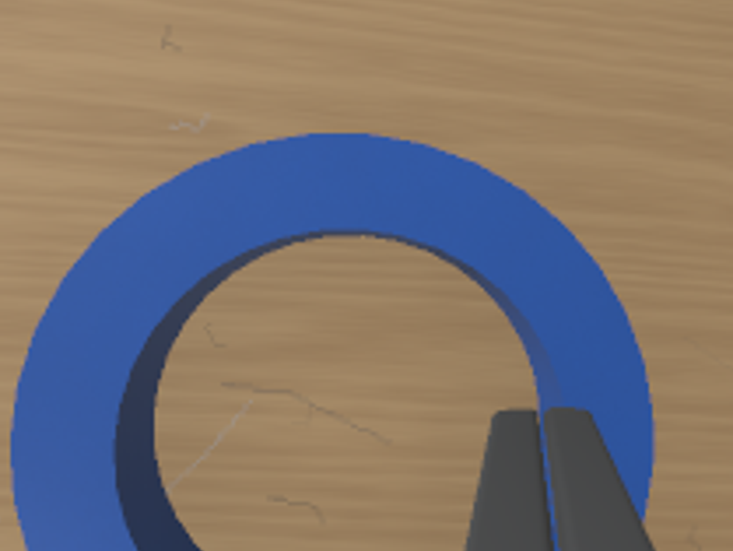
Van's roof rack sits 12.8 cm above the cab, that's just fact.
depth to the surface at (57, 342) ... 13.6 cm
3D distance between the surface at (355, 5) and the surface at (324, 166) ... 4.2 cm
